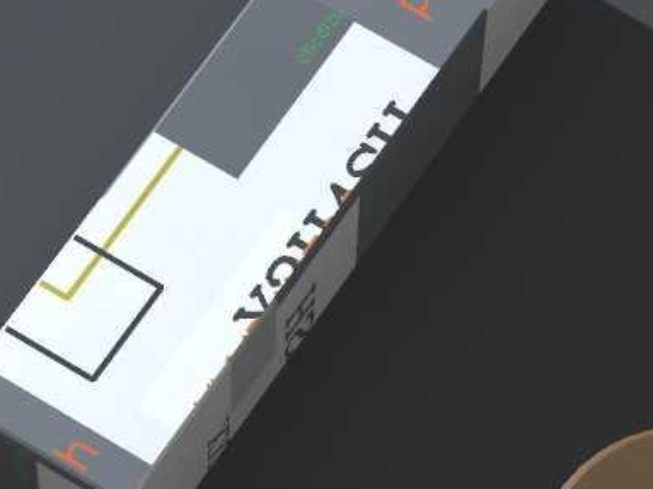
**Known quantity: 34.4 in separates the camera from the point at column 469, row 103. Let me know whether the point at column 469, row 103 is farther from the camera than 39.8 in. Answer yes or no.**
no

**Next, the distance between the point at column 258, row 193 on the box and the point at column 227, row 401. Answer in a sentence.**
It comes to 1.5 in.

